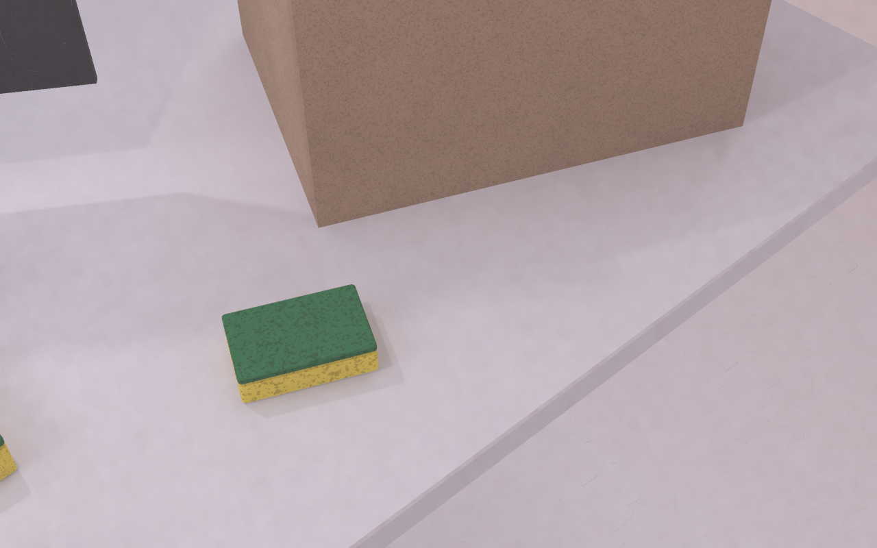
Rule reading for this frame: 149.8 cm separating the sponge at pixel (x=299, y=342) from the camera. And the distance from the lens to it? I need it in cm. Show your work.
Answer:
Distance from the camera ≈ 149.8 cm, as given
No estimate is needed, so the answer is 149.8 cm.
